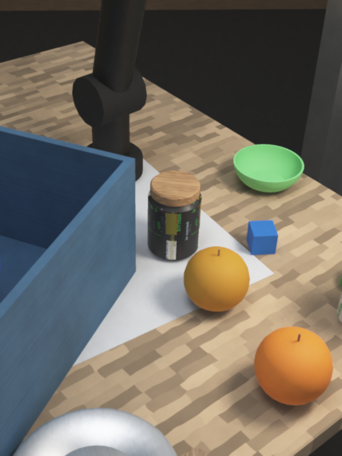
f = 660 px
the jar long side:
11.6 cm
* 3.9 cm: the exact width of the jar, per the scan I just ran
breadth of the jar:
3.9 cm
